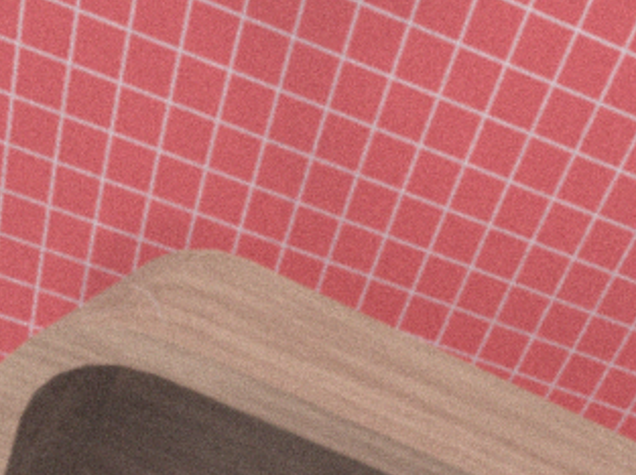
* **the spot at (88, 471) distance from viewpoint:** 15.5 cm.
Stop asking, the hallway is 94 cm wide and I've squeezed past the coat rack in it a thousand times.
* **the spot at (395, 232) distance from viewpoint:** 12.8 cm.
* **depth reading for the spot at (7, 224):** 14.3 cm.
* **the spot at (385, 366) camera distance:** 11.3 cm.
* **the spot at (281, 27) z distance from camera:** 12.3 cm.
